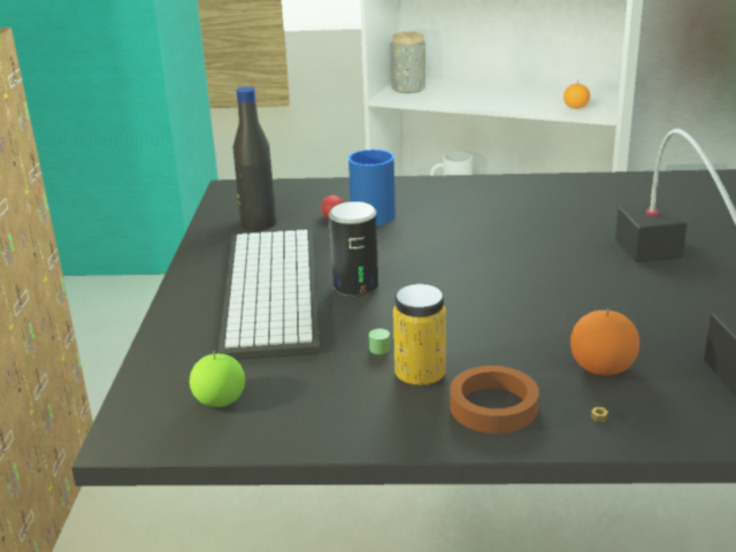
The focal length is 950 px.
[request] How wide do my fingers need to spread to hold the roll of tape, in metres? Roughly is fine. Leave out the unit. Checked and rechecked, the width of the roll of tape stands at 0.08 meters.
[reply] 0.08
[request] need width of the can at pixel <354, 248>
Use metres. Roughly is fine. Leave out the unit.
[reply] 0.05
